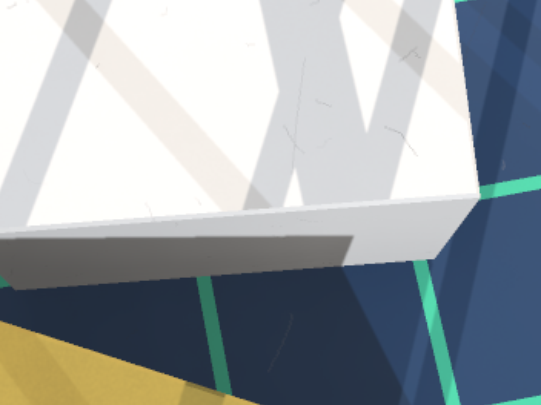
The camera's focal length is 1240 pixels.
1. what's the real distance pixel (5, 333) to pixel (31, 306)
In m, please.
0.071
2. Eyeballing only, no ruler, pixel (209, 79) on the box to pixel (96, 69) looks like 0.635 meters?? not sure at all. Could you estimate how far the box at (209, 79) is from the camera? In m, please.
0.243
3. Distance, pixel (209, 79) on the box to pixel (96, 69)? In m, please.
0.022
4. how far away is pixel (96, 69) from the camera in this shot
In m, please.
0.243
